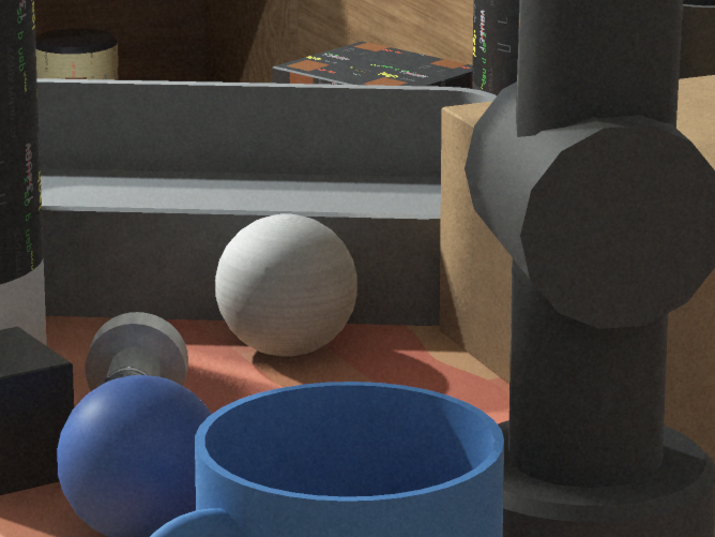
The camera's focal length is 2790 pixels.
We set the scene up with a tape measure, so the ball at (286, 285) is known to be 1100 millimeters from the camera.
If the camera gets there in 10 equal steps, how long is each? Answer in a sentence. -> That comes to 110 millimeters.
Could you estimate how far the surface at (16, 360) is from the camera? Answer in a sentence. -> Along the camera's viewing axis, the surface at (16, 360) is 1003 millimeters out.
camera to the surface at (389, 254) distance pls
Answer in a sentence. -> Measured from the camera, the surface at (389, 254) is 1158 millimeters away.
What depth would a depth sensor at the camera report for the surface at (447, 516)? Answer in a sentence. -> Relative to the camera, the surface at (447, 516) sits at a depth of 808 millimeters.
